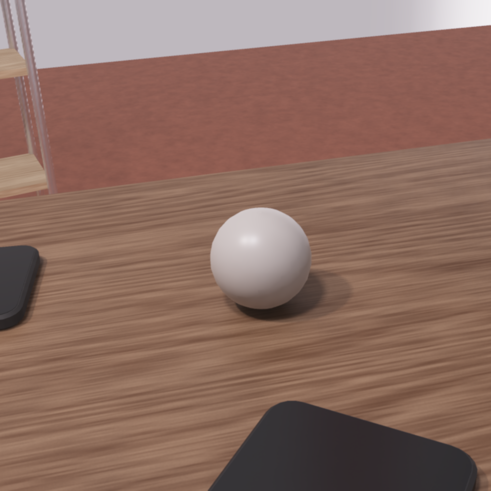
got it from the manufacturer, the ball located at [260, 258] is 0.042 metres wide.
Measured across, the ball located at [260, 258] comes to 0.042 metres.
